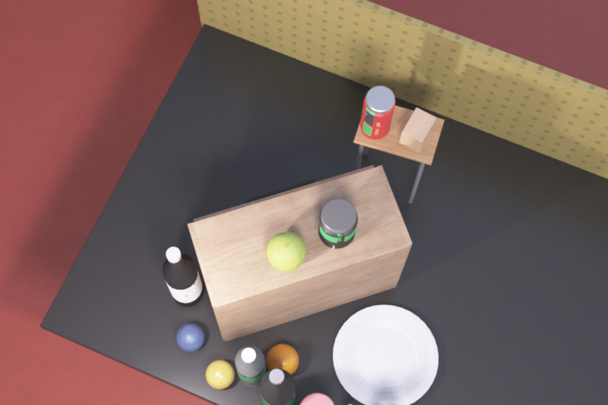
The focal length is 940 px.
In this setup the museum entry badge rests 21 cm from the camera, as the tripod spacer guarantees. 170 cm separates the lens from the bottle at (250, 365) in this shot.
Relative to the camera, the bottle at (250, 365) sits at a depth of 170 cm.
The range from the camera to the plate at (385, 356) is 185 cm.
